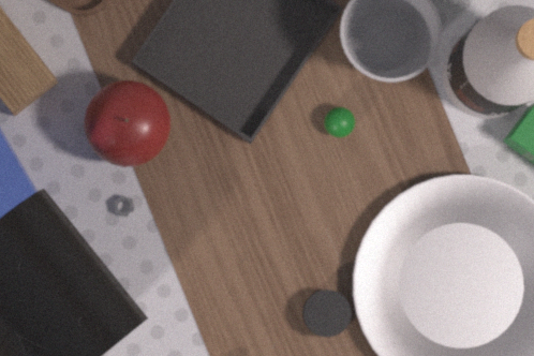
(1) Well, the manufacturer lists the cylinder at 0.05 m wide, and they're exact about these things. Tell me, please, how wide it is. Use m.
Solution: 0.05 m
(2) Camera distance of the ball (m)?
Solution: ~2.85 m
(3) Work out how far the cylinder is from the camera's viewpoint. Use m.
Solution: ~2.84 m
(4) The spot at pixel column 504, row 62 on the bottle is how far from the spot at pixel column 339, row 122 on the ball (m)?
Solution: ~0.3 m
